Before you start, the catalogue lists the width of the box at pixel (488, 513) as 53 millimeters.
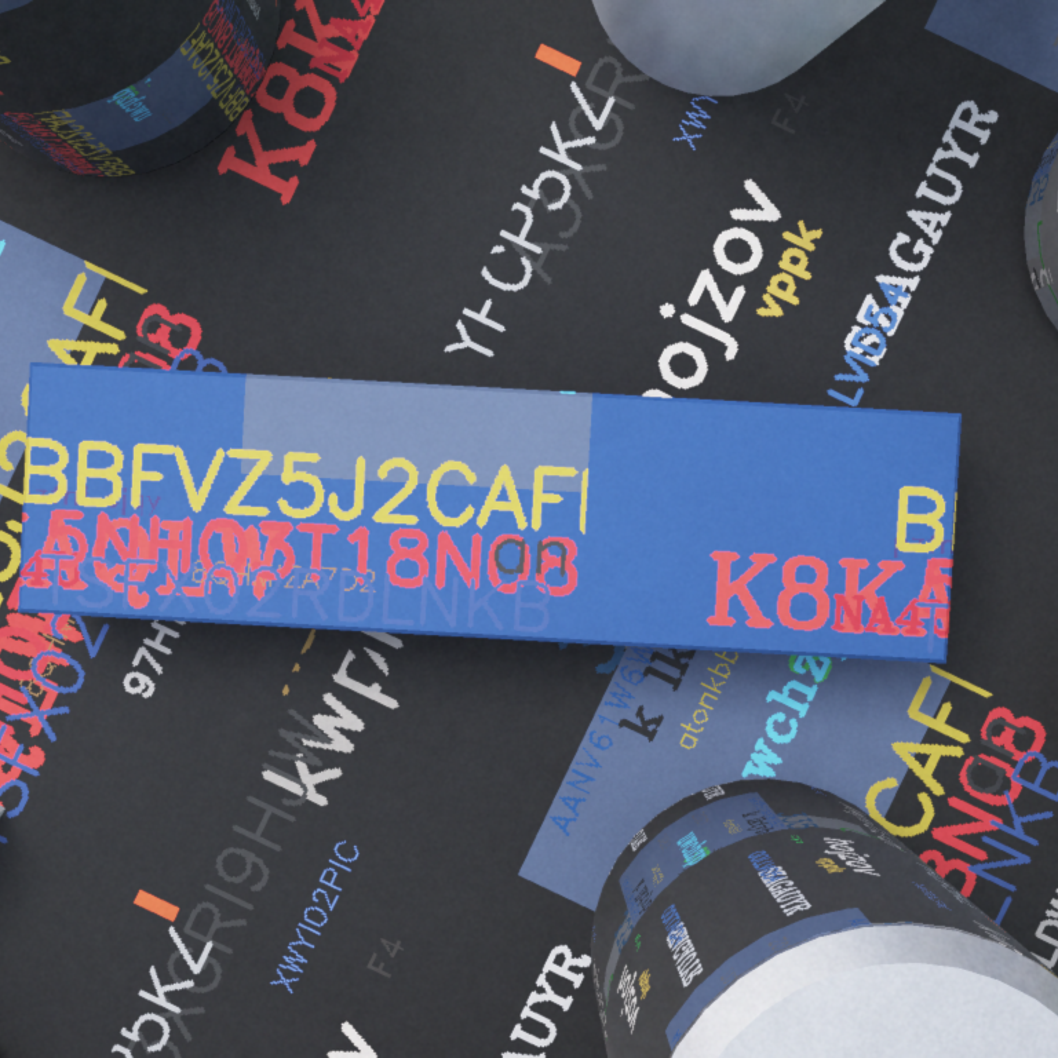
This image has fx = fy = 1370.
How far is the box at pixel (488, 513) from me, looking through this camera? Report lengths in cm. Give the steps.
Actual span = 5.3 cm, as given
Endpoints: (482, 636), (495, 388)
Span in pixels = √((495 - 482)² + (636 - 388)²) = 248 px
Depth = focal length × actual span / span in pixels = 1370 × 5.3 / 248 = 29.3 cm
